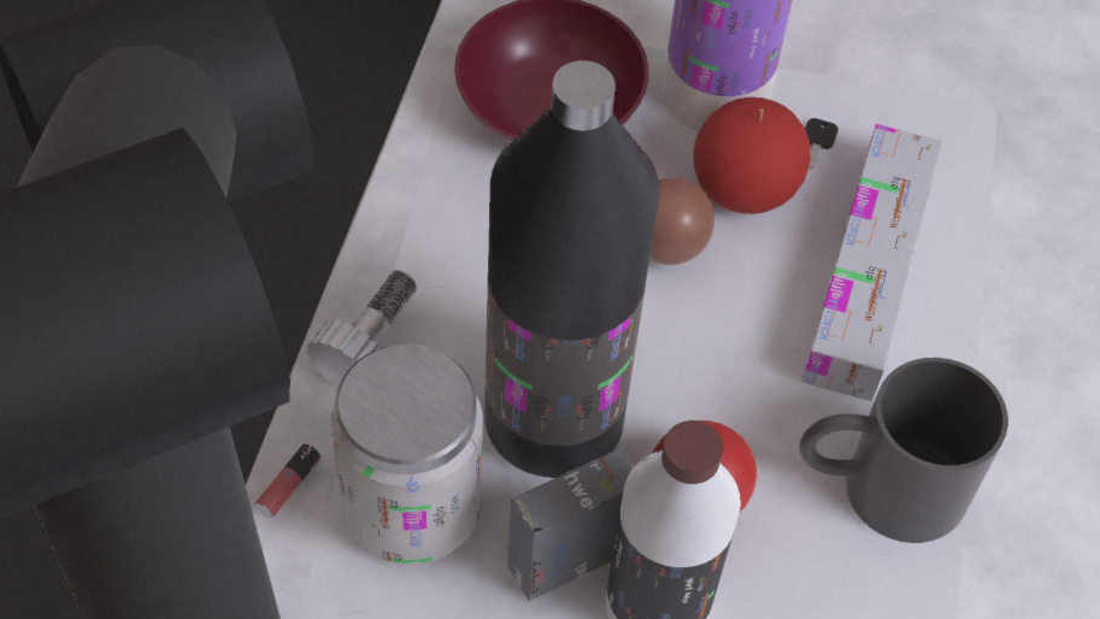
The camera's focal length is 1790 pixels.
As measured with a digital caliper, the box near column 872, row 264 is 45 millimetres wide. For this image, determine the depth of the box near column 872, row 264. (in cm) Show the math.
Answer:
Physical size ≈ 4.5 cm, as given
Endpoints: (839, 252), (909, 272)
Apparent size = sqrt((909 - 839)^2 + (272 - 252)^2) = 73 px
Depth = focal length * physical size / apparent size = 1790 * 4.5 / 73 = 110.3 cm
